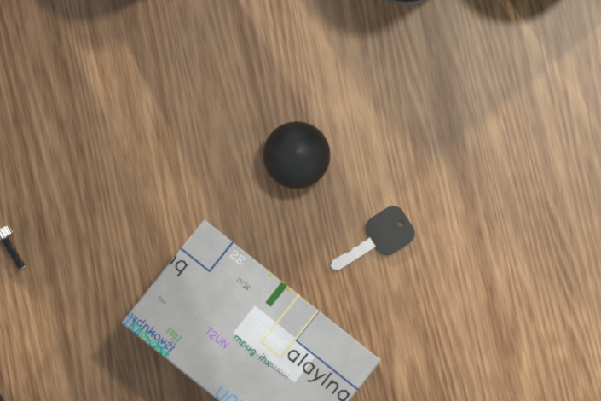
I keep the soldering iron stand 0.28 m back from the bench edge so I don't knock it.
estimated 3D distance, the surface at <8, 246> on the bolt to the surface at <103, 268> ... 0.06 m.
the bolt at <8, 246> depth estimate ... 1.8 m.
